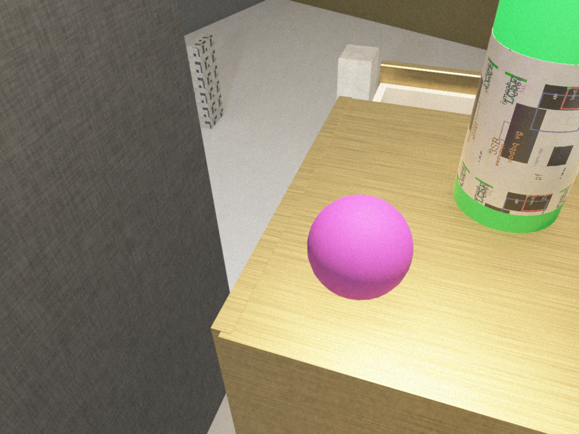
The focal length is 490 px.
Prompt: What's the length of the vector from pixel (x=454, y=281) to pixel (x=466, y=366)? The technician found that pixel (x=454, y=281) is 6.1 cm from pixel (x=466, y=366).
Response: It's 6.1 cm, as stated.

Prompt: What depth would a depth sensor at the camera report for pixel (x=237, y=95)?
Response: The camera is 338.9 cm from pixel (x=237, y=95).

